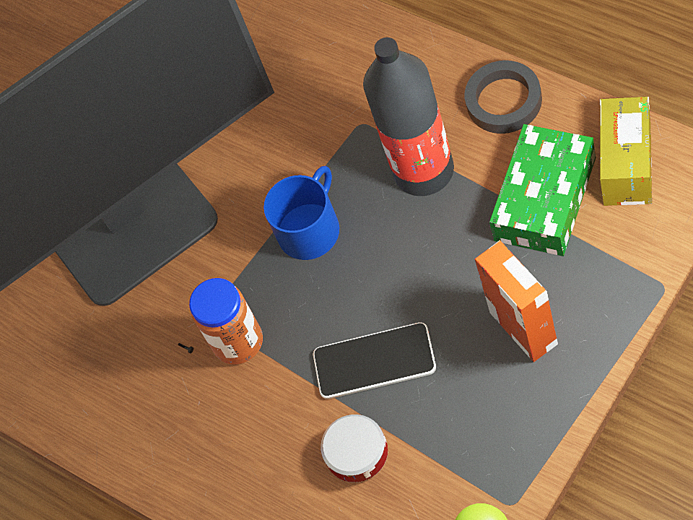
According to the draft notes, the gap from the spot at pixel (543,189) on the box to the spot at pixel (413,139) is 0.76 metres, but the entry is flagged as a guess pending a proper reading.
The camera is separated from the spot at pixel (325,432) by 2.33 metres.
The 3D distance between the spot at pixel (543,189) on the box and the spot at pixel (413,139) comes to 0.19 metres.
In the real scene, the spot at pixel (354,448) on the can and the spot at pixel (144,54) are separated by 0.58 metres, point to point.
